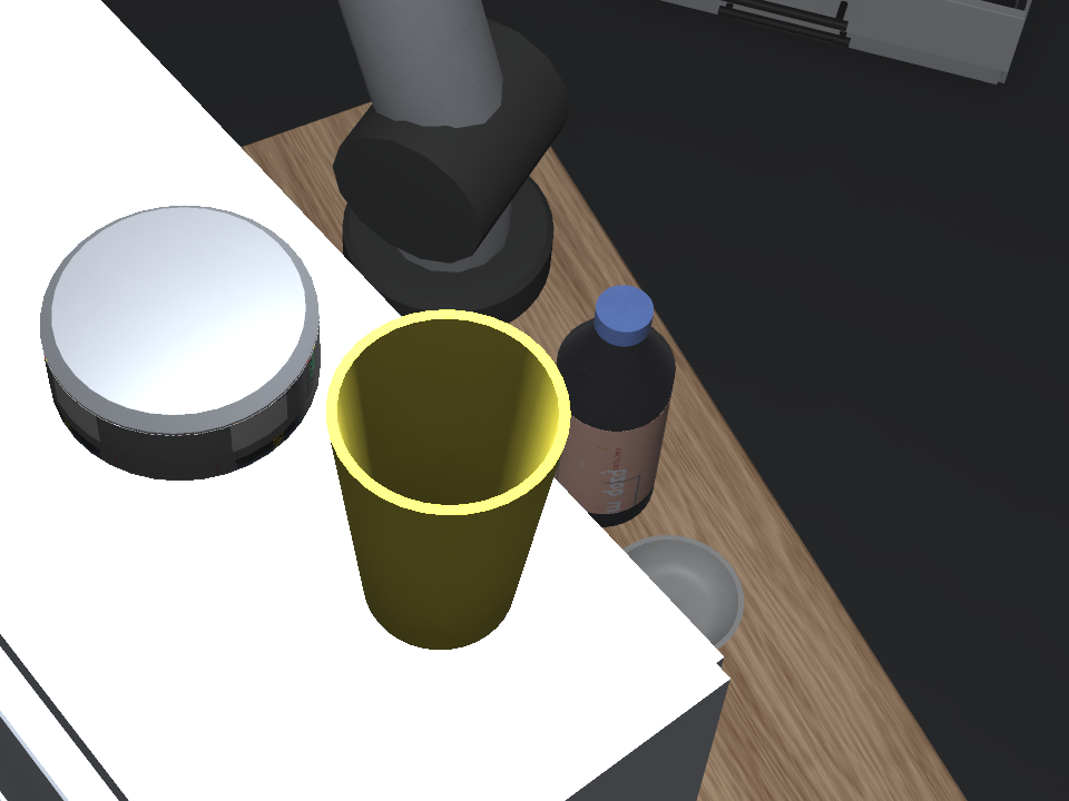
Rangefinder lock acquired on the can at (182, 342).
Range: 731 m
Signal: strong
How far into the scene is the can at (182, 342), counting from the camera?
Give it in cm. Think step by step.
731 m can't be right, so I'll go by the picture.
Real size ≈ 8.3 cm
Opposite edges: (43, 352), (320, 333)
Size in pixels = √((320 − 43)² + (352 − 333)²) = 278 px
Focal length ≈ 2430 px
Distance = focal length × real size ÷ size in pixels = 2430 × 8.3 ÷ 278 = 72.6 cm
